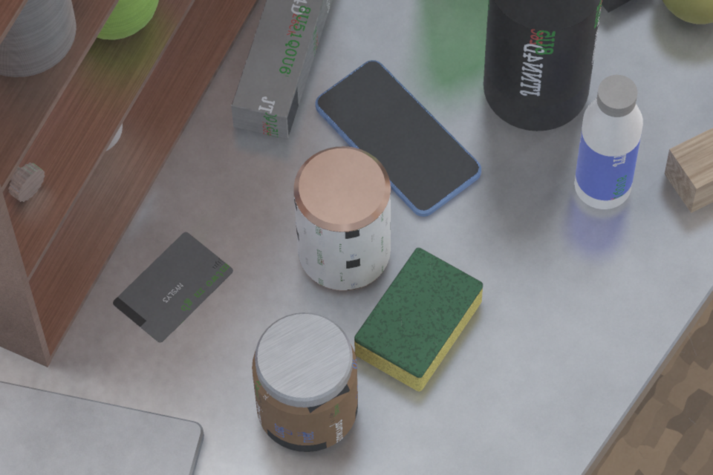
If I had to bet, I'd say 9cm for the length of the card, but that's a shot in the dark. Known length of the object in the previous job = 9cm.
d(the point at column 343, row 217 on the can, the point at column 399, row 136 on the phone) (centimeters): 17
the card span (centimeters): 8
